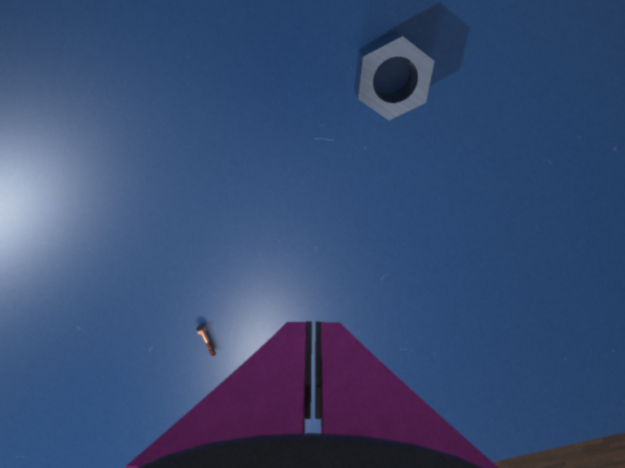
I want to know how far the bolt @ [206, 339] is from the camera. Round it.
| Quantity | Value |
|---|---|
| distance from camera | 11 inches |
11 inches
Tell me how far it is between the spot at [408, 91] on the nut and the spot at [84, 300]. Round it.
About 9 inches
